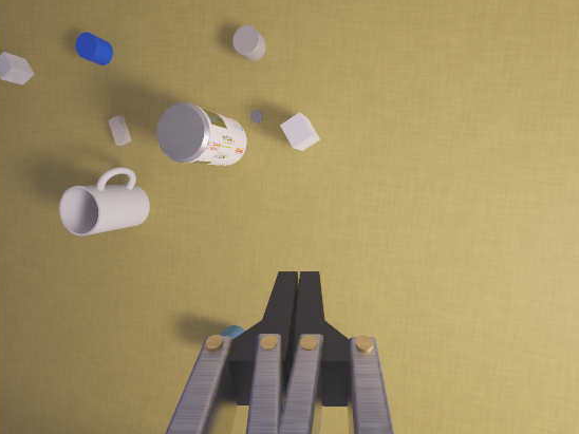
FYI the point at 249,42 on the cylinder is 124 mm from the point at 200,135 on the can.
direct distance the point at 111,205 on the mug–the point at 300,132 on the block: 222 mm
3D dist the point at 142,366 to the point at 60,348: 135 mm
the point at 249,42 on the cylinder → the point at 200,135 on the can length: 124 mm
